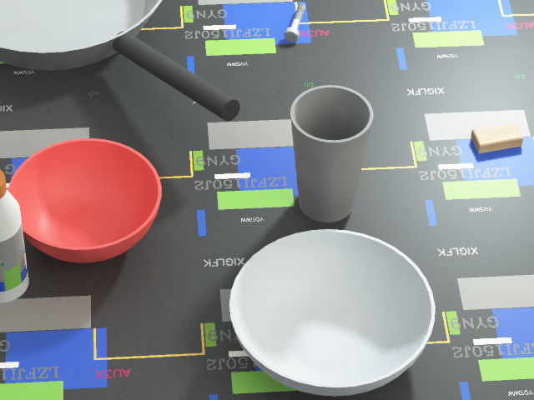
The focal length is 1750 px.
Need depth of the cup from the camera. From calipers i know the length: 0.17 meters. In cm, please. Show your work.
Physical span = 17.0 cm (your figure)
Opposite edges: (331, 85), (331, 222)
Apparent span = 222 - 85 = 137 px
Distance from the camera = focal length · physical span / apparent span = 1750 · 17.0 / 137 = 217.2 cm
